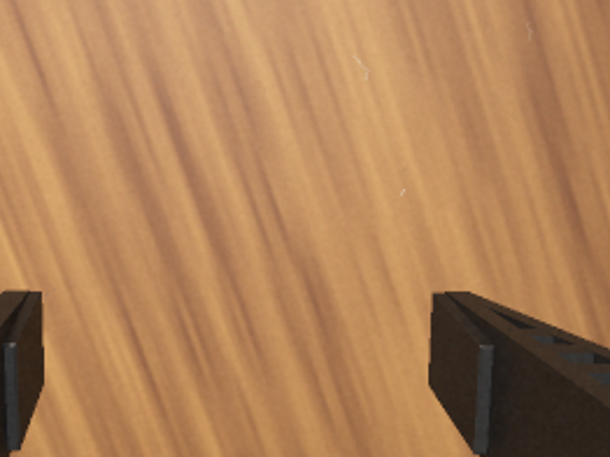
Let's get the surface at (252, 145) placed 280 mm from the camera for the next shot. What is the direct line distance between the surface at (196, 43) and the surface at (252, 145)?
28 mm
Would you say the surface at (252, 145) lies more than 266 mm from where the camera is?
no
